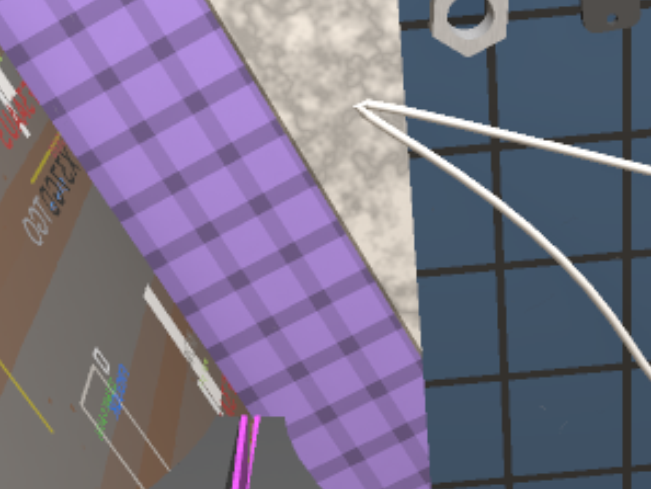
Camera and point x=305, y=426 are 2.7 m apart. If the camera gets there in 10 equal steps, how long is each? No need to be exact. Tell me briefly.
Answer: Going by the figure you gave, it's 0.27 m.
